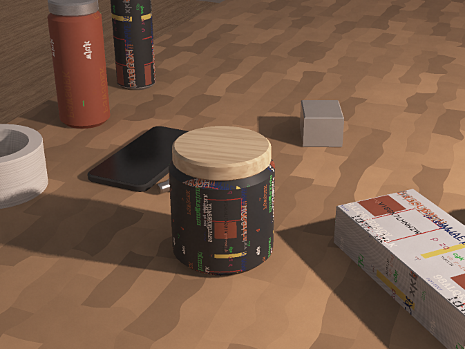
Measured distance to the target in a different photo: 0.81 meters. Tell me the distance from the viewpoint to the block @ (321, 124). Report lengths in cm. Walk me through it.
Real span: about 5.0 cm
Opposite edges: (300, 123), (343, 123)
Span in pixels = 343 - 300 = 43 px
Focal length: about 770 px
Depth = focal length * real span / span in pixels = 770 * 5.0 / 43 = 89.5 cm
